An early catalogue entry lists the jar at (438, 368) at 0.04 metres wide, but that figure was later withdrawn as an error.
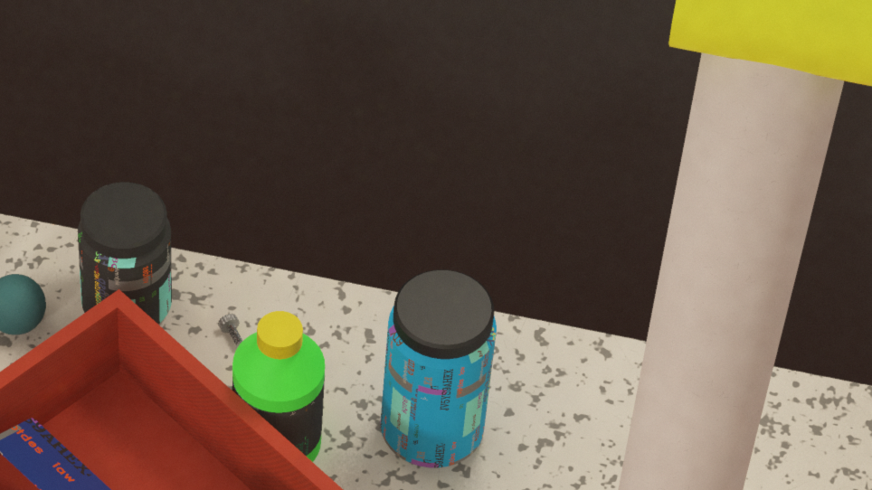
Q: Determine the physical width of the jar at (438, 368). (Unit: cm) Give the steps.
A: Distance from the camera: about 201.1 cm
Edges: (386, 363), (490, 373)
Apparent span = sqrt((490 - 386)^2 + (373 - 363)^2) = 104 px
Focal length: about 3050 px
Actual span = distance from the camera * apparent span / focal length = 201.1 * 104 / 3050 = 6.9 cm
